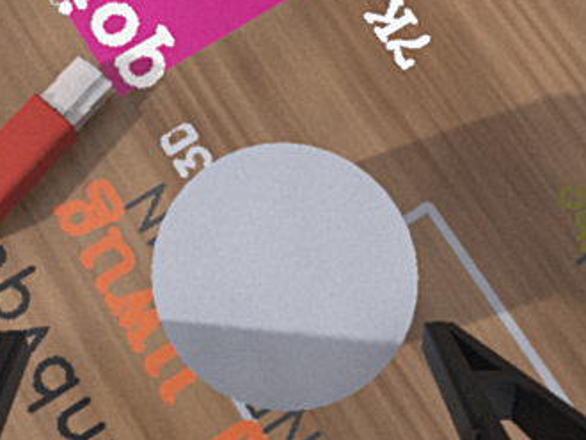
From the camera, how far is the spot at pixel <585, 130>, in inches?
9
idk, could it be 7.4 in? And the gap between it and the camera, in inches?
9
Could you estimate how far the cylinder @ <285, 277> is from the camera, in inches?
5.8
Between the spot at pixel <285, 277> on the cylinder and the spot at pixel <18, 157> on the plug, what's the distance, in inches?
3.3
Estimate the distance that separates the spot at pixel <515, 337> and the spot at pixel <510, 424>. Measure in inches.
0.8
